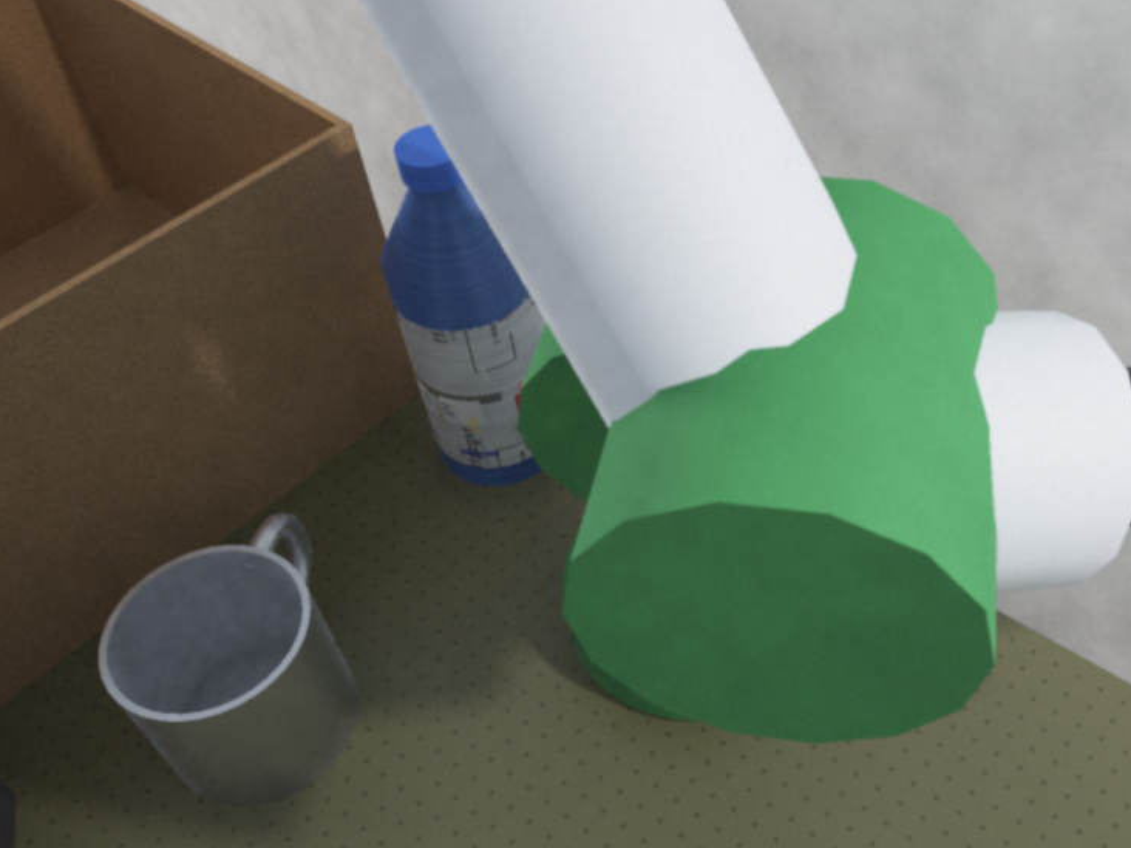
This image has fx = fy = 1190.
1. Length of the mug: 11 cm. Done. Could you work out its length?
11 cm
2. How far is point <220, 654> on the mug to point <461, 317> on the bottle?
19.2 cm
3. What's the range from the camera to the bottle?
53.1 cm
